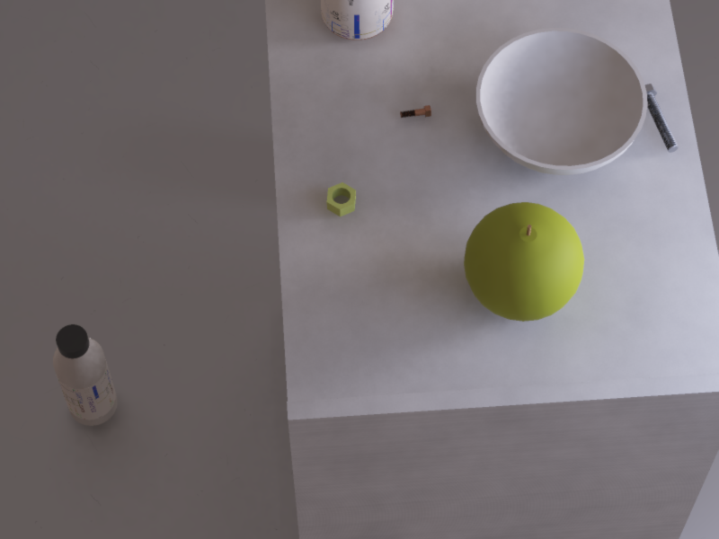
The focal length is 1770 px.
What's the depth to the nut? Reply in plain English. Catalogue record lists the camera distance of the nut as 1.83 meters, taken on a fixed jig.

The answer is 1.83 meters.

